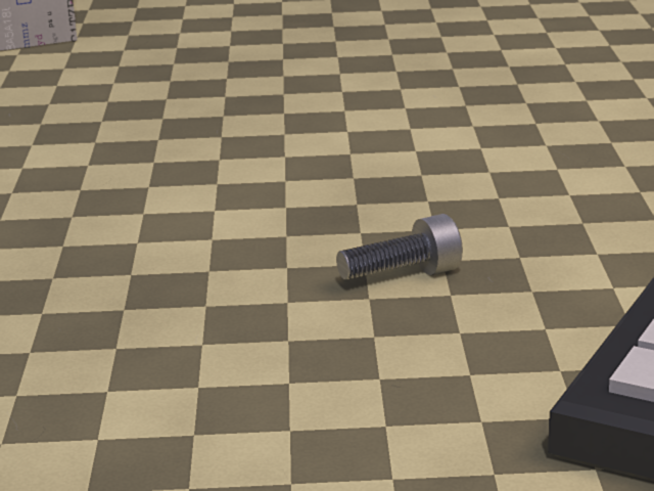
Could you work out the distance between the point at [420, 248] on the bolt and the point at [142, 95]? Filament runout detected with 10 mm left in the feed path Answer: About 186 mm.
